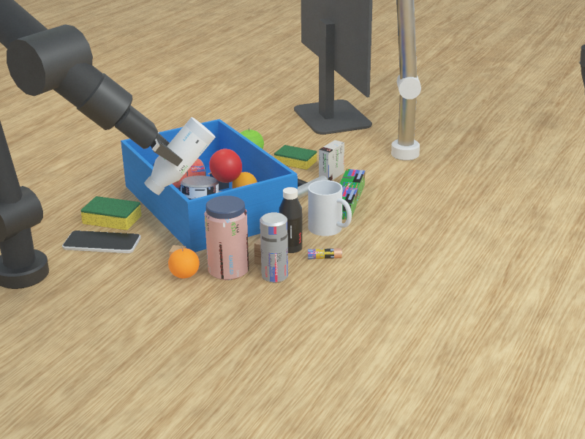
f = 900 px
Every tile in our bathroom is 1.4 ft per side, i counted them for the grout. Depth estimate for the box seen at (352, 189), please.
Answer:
6.8 ft
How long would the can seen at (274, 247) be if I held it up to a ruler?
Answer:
0.5 ft
